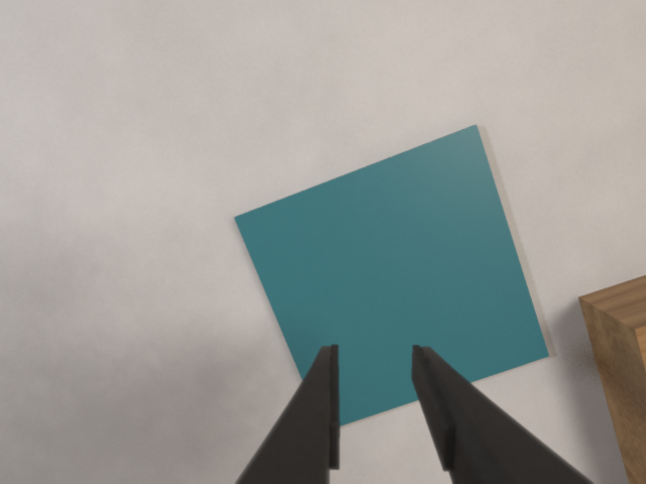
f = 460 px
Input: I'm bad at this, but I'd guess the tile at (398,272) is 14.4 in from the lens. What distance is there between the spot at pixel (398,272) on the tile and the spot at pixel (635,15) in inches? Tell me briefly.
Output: Roughly 5.1 in.
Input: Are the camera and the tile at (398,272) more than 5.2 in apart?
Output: yes
